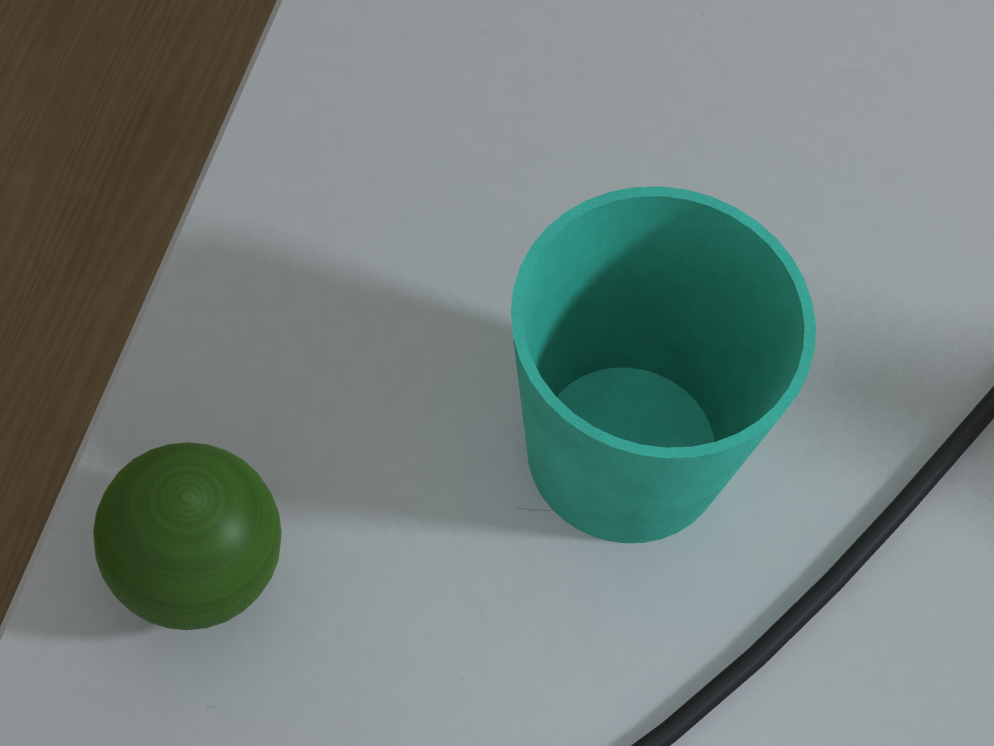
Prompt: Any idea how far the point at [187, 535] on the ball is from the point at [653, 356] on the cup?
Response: About 152 millimetres.

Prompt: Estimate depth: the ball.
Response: Roughly 811 millimetres.

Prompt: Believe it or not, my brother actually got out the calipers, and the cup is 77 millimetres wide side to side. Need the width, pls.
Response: Based on your figure, 77 millimetres.

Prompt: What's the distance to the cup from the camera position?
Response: 888 millimetres from the camera.

